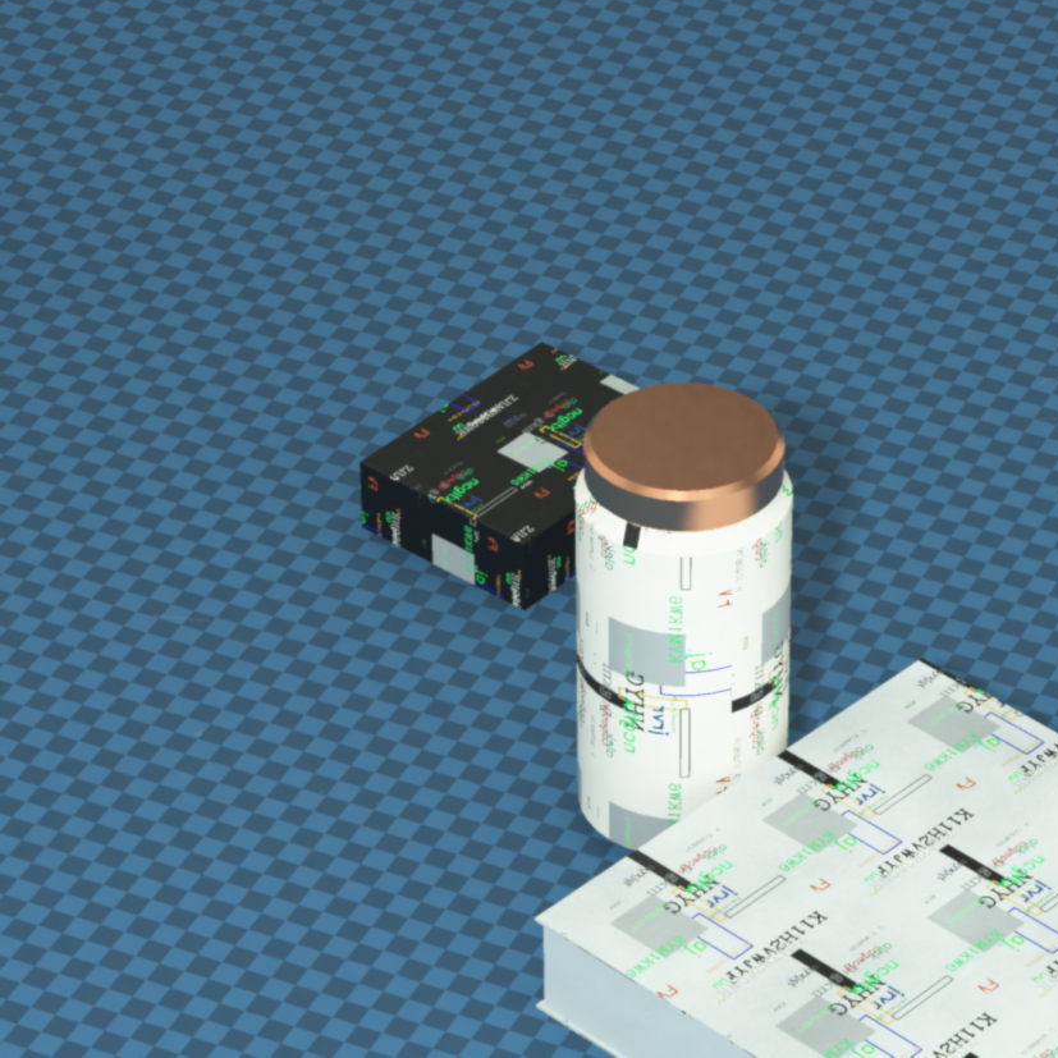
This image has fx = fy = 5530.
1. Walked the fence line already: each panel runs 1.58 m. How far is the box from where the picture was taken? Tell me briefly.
The camera is separated from the box by 1.78 m.
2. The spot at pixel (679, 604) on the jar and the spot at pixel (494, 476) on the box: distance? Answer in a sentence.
A string stretched from the spot at pixel (679, 604) on the jar to the spot at pixel (494, 476) on the box would measure 0.19 m.
